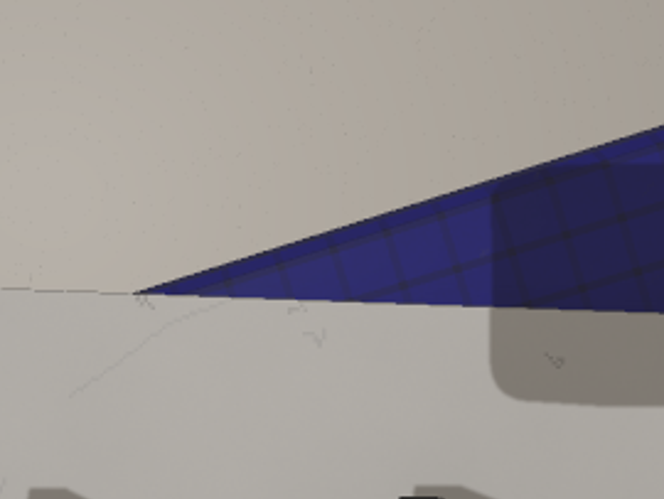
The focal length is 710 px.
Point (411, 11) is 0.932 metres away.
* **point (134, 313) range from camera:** 0.105 metres
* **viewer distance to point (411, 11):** 0.932 metres
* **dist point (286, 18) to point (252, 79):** 0.089 metres
